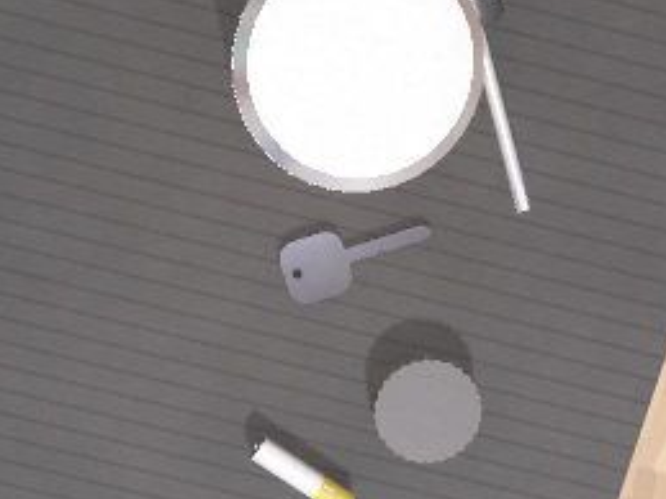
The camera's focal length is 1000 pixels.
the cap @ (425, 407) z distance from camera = 39.1 centimetres
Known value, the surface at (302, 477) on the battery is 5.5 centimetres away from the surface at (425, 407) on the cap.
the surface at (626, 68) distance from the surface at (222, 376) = 19.2 centimetres
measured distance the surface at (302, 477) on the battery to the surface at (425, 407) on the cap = 5.5 centimetres
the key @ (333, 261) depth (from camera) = 38.6 centimetres
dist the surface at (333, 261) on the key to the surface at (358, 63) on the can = 13.7 centimetres
